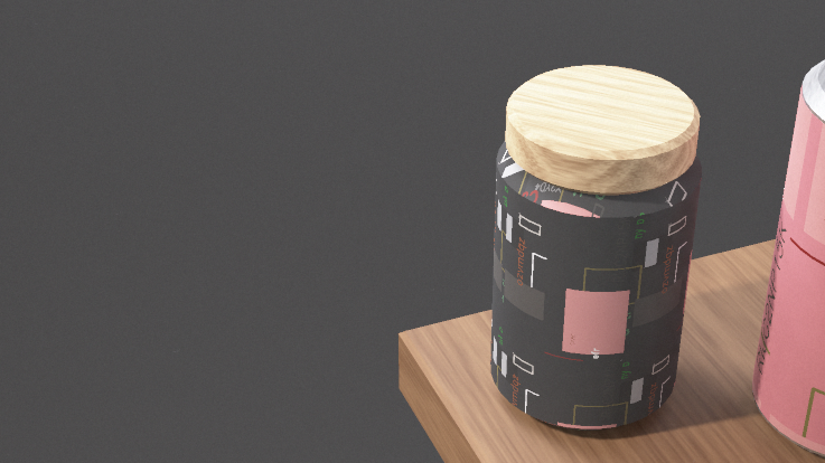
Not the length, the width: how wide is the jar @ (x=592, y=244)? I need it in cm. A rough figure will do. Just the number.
6
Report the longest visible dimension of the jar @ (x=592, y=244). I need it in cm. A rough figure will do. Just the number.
12
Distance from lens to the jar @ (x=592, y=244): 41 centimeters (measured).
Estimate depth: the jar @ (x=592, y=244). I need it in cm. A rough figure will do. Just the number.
41
